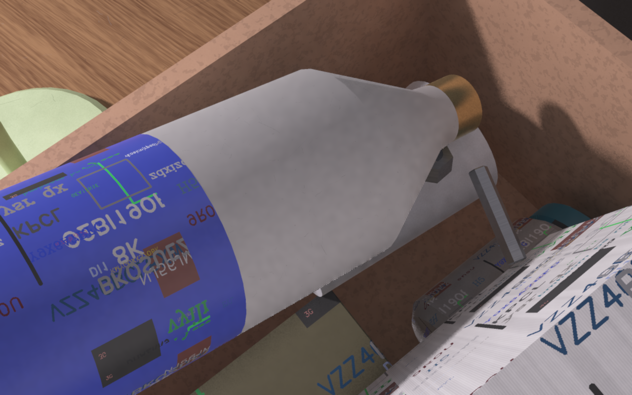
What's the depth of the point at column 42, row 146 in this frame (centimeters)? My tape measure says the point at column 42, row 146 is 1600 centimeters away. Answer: It looks closer to 54.3 centimeters, so I'd double-check that 1600 centimeters.
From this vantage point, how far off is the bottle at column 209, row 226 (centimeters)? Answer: About 28.1 centimeters
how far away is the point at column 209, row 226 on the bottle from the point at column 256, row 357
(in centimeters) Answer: About 15.7 centimeters
